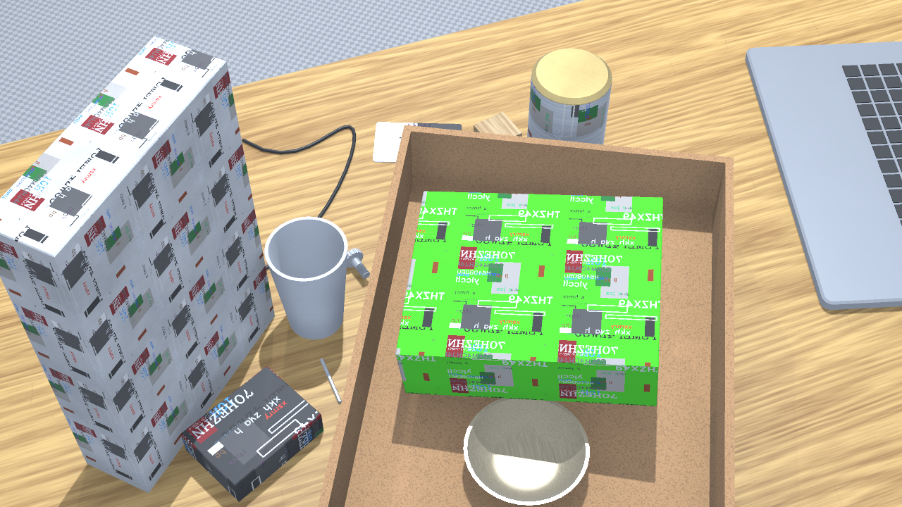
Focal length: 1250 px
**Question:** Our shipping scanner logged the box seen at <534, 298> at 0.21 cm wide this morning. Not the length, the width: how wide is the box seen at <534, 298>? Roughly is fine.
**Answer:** I think there's been a mix-up: it looks like 20 cm, not 0.21 cm.

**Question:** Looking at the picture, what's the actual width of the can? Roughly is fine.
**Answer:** 7 cm

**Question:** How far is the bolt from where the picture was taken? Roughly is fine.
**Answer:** 113 cm

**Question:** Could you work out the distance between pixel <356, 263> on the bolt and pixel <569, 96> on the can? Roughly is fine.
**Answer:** 24 cm

